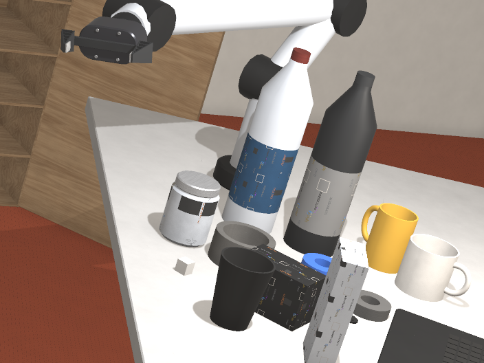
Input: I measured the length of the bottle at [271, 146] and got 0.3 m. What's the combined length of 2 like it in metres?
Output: 0.6
